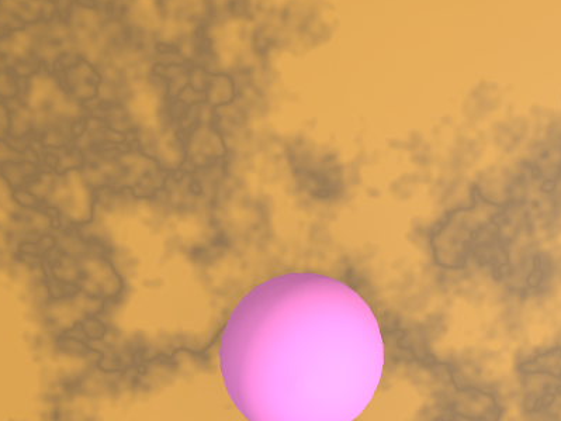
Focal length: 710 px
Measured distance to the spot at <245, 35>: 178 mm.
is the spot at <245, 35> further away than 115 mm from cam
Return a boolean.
true
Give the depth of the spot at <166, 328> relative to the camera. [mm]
190 mm
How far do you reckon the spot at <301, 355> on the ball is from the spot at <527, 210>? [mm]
74 mm
